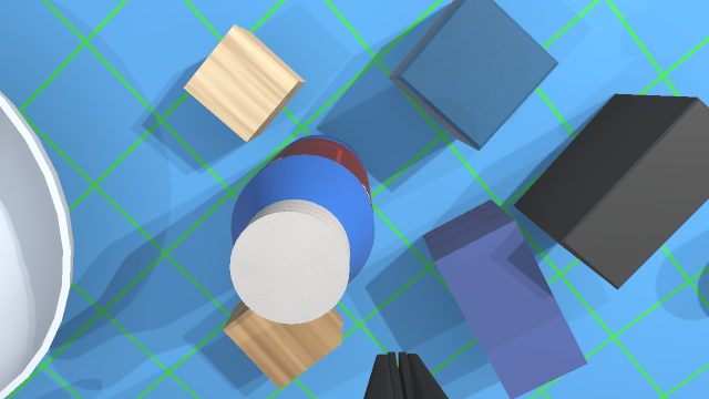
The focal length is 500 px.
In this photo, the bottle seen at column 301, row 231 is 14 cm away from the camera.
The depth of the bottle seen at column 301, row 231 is 14 cm.
